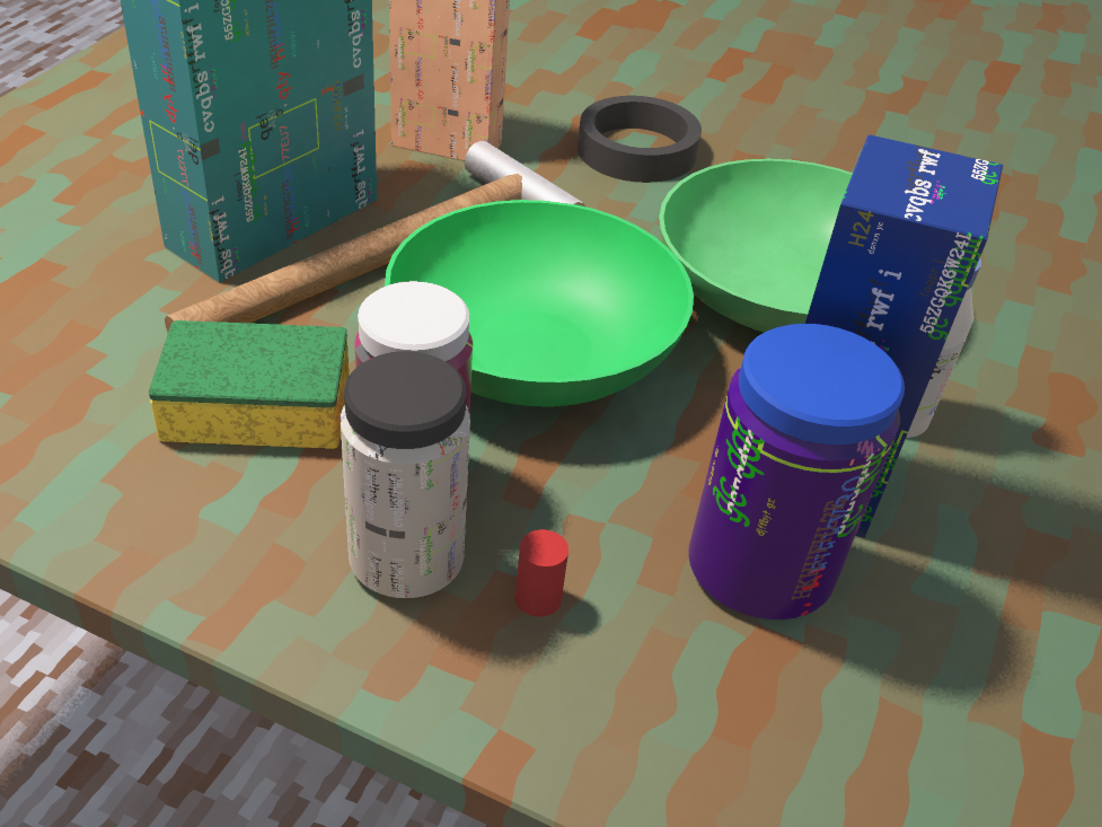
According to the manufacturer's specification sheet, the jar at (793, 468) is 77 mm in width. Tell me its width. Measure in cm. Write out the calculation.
Real span ~ 7.7 cm (your figure)
No estimate is needed, so the answer is 7.7 cm.
